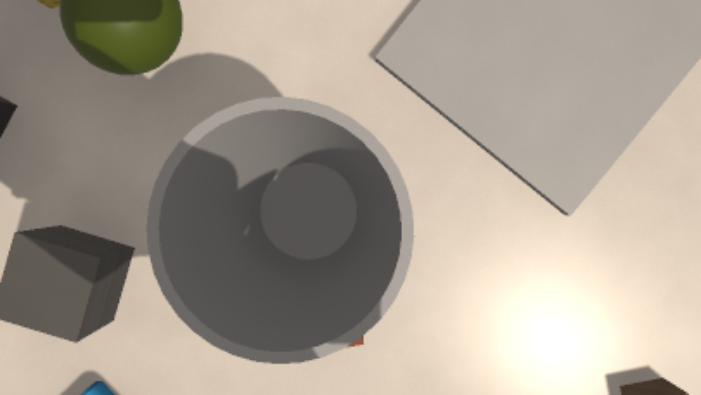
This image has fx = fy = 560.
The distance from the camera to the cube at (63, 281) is 20.1cm.
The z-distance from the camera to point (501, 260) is 23.3cm.
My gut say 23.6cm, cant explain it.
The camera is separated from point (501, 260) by 23.3cm.
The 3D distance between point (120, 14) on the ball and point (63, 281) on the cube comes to 9.7cm.
